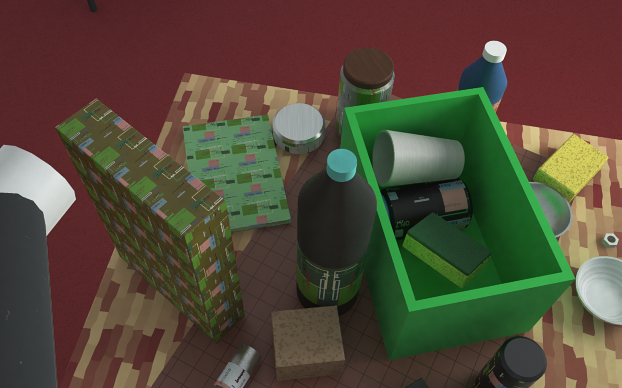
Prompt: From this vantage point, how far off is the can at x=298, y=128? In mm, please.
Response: Around 1004mm.

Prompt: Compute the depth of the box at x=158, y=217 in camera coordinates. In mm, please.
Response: Around 614mm.

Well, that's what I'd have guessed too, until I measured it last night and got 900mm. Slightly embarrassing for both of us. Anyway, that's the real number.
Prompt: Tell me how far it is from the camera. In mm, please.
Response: 900mm.

